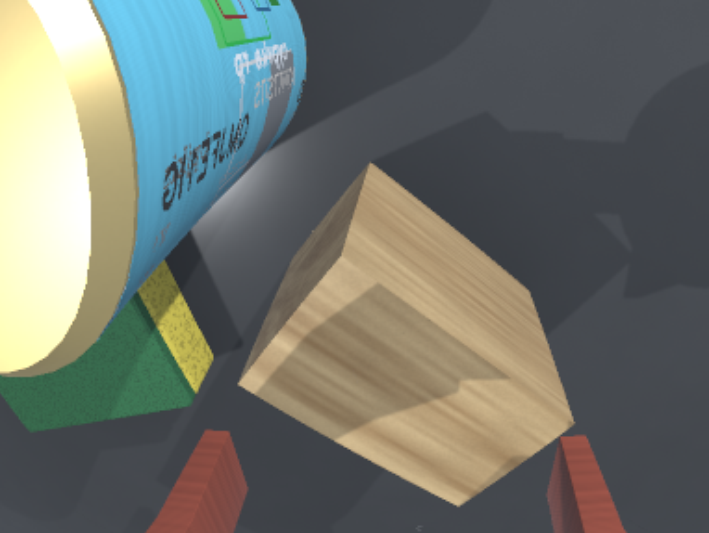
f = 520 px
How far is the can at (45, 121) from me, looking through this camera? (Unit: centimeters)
Approximately 5.1cm.
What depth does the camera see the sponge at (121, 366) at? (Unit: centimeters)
Approximately 17.4cm.
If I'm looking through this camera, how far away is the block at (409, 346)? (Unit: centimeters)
Approximately 11.1cm.
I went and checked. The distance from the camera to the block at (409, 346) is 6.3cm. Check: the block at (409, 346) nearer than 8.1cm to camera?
Yes.
